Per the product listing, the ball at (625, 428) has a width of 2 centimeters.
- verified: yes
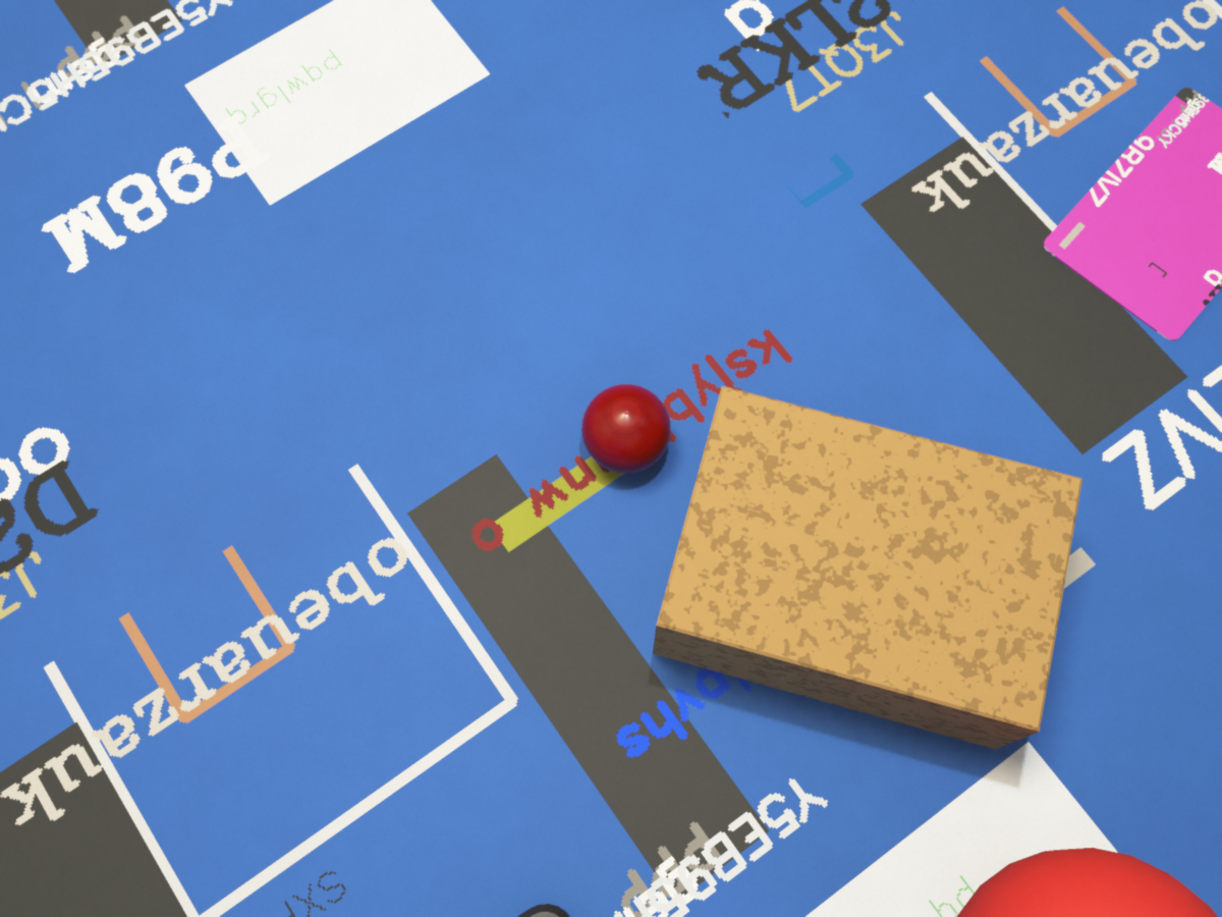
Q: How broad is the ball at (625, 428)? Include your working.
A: Real size ≈ 2.0 cm (your figure)
There's nothing to calculate: the width is 2.0 cm.
